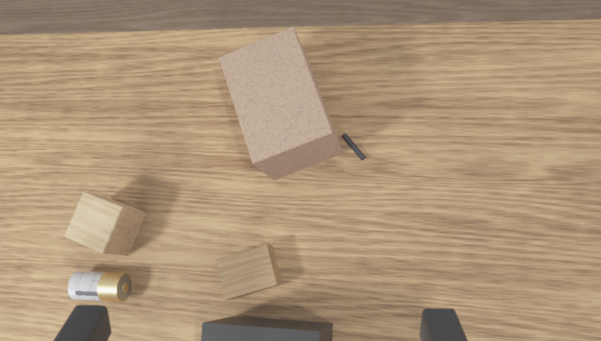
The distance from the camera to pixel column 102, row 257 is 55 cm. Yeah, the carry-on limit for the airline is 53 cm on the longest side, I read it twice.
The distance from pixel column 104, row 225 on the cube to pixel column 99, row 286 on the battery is 6 cm.
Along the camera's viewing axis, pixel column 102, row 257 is 55 cm out.
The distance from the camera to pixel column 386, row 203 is 50 cm.
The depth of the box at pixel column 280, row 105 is 46 cm.
